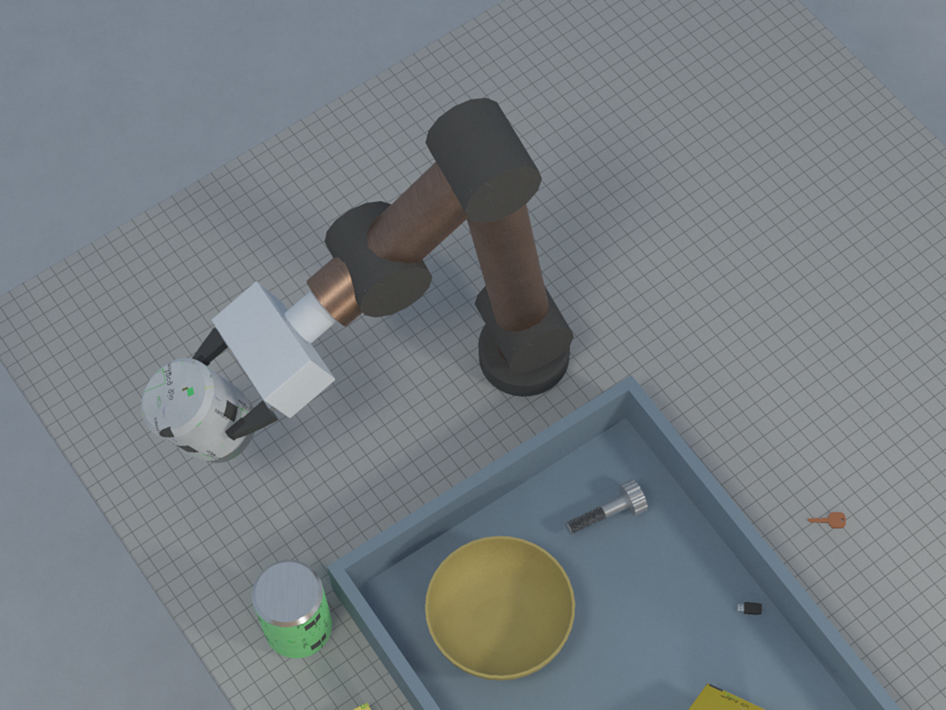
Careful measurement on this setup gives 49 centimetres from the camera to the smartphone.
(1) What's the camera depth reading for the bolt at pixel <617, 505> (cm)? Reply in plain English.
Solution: About 208 centimetres.
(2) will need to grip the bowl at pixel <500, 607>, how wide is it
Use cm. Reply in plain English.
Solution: That'd be about 16 centimetres.
